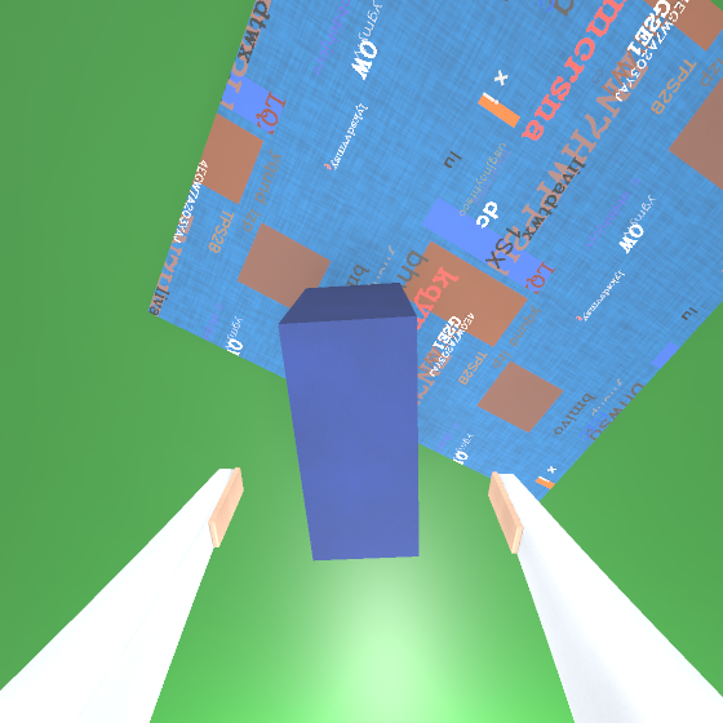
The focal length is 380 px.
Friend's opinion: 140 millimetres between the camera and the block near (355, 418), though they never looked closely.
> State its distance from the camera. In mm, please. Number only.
165
